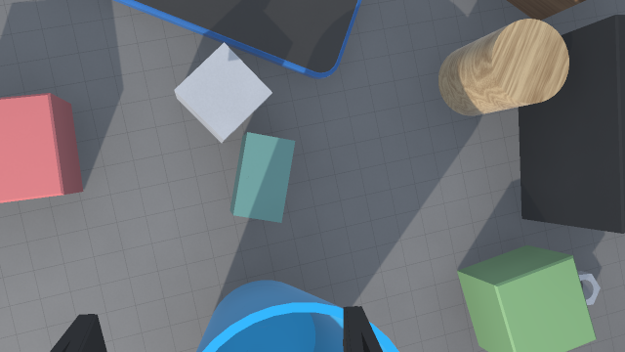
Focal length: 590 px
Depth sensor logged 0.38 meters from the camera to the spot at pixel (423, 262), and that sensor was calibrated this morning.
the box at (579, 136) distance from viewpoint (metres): 0.328
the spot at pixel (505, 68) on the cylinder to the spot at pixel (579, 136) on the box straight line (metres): 0.06
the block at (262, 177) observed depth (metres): 0.321
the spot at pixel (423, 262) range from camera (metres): 0.38
